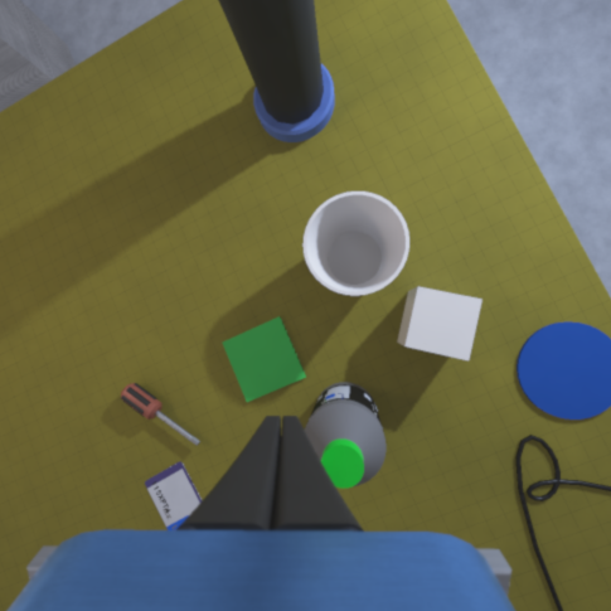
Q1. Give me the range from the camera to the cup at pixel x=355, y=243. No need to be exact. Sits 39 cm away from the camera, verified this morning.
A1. 39 cm.

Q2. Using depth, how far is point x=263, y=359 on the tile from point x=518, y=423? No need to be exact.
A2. 27 cm.

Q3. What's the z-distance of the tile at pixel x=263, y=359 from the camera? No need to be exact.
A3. 40 cm.

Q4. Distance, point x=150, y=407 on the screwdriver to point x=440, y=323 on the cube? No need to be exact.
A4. 32 cm.

